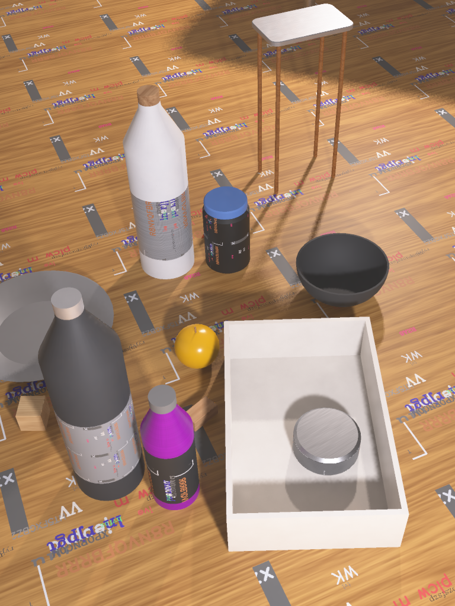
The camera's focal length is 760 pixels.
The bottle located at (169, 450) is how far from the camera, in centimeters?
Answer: 83.7 centimetres
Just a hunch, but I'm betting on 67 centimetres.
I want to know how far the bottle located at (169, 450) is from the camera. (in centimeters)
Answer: 83.7 centimetres
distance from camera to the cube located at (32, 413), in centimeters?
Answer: 99.6 centimetres
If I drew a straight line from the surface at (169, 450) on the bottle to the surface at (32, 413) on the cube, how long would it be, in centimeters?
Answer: 25 centimetres
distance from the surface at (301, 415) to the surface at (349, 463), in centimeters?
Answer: 10.3 centimetres
